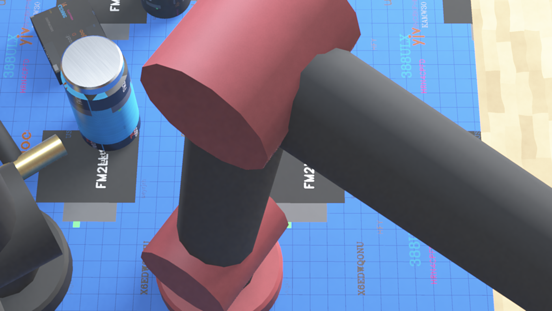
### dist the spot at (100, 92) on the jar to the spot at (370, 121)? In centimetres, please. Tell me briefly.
Roughly 53 centimetres in a straight line.

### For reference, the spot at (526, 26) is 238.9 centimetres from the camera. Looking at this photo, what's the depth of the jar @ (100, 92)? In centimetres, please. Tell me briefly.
124.2 centimetres from the camera.

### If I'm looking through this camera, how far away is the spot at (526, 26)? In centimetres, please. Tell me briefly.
The answer is 238.9 centimetres.

